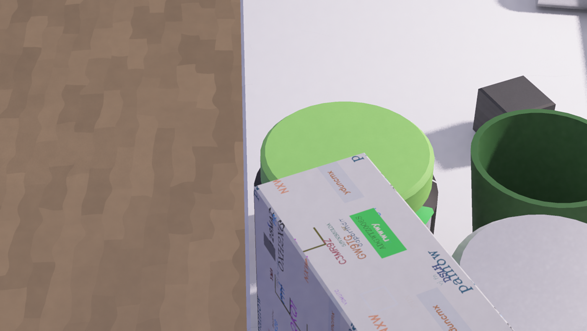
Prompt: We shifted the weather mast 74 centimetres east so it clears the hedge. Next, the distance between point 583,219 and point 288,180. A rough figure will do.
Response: 18 centimetres

